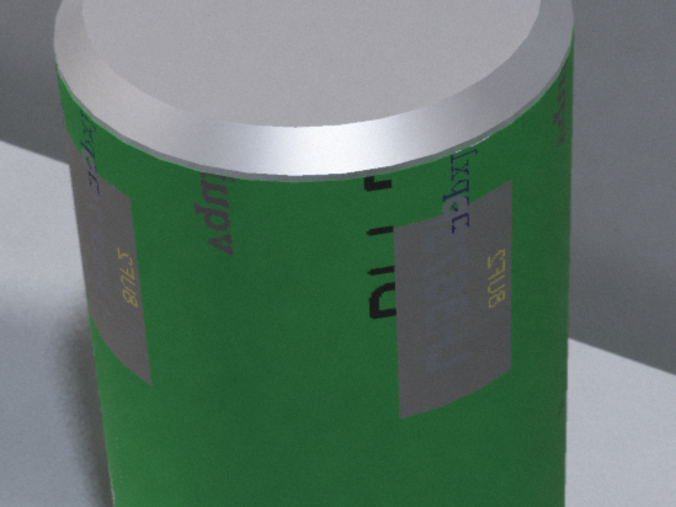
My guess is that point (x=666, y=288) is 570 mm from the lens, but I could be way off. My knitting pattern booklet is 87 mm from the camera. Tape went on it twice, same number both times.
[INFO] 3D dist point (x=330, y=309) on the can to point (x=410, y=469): 31 mm.
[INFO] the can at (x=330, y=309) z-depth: 327 mm.
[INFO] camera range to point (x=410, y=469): 346 mm.
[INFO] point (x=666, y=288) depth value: 473 mm.
